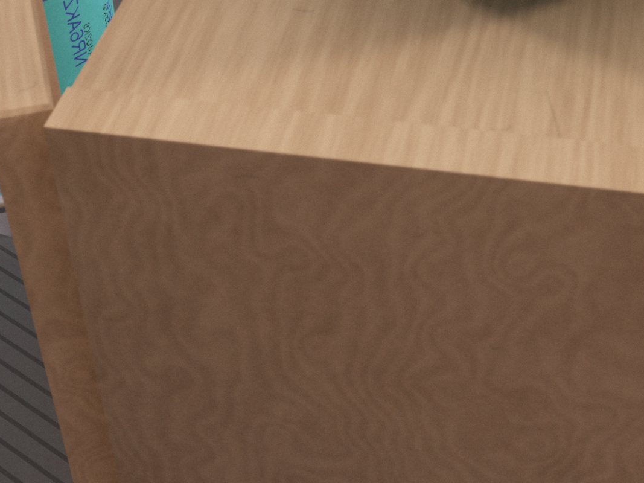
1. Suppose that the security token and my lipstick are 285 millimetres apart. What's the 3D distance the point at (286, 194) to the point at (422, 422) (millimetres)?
68
